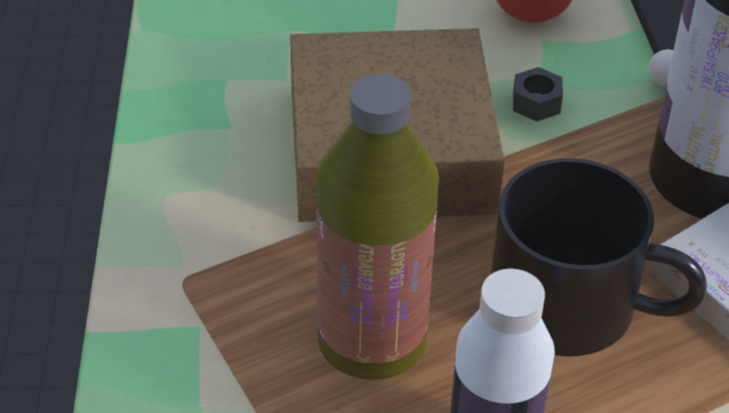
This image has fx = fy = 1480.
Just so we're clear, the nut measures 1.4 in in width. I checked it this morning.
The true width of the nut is 1.4 in.
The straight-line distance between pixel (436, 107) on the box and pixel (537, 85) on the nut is 4.7 in.
